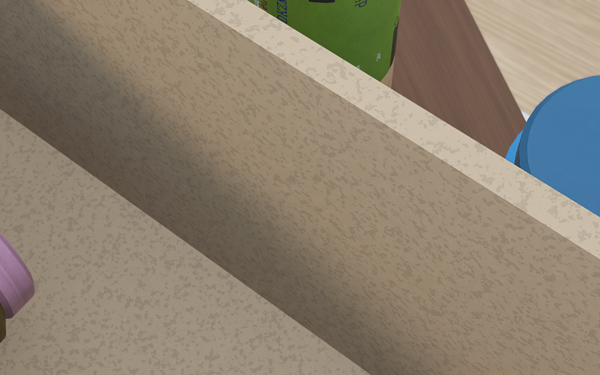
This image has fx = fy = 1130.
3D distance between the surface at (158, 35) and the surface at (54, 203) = 154 millimetres
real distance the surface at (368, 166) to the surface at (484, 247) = 39 millimetres
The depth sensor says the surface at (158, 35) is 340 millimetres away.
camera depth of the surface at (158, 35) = 340 millimetres
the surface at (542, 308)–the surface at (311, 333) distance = 150 millimetres
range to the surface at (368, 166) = 313 millimetres
